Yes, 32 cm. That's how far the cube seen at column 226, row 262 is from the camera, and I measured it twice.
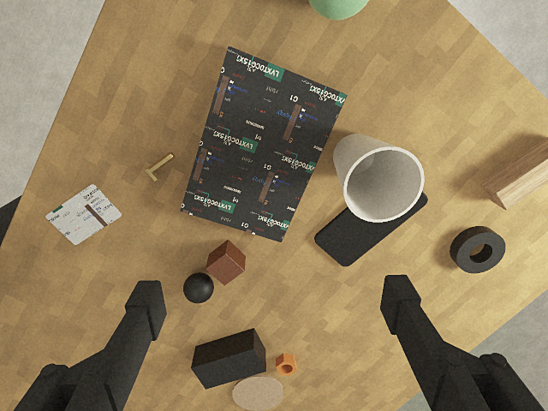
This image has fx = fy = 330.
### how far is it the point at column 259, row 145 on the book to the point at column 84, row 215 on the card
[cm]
18.8

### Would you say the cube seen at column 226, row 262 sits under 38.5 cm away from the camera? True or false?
true

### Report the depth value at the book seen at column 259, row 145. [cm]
28.3

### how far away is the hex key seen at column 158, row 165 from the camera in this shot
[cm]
29.9

